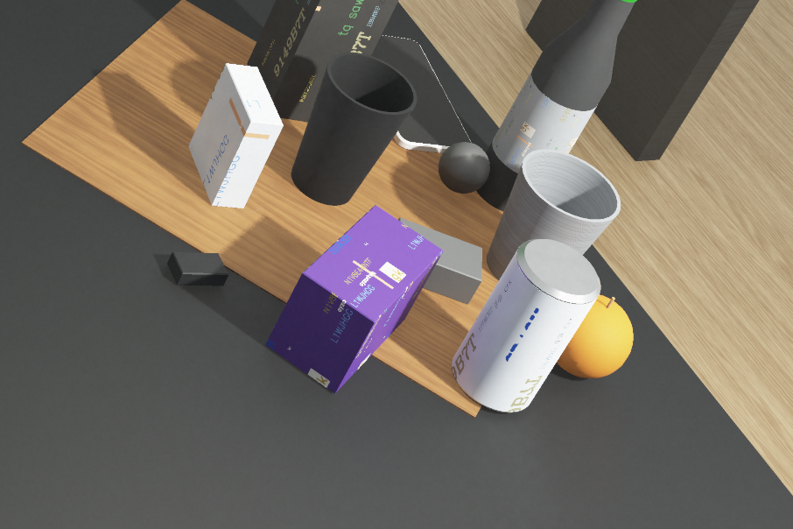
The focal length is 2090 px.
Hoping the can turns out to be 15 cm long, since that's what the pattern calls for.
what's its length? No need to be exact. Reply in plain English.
13 cm, roughly.

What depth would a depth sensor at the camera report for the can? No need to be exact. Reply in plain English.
Around 149 cm.

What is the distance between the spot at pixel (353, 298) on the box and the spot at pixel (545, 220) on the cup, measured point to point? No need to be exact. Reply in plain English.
Roughly 23 cm in a straight line.

